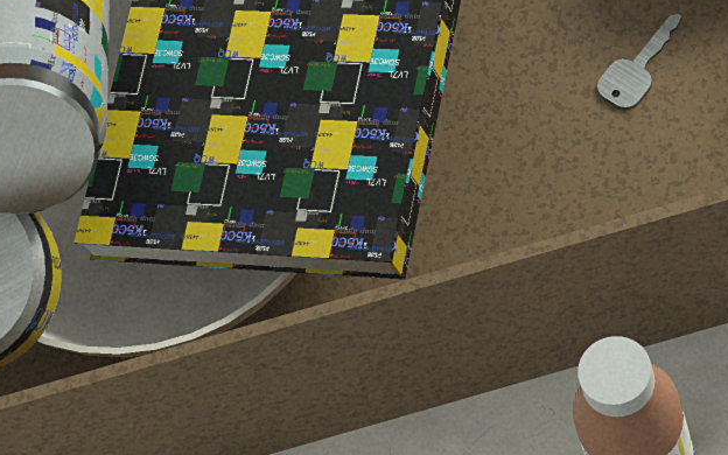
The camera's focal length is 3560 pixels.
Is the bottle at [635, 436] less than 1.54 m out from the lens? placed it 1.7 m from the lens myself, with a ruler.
No

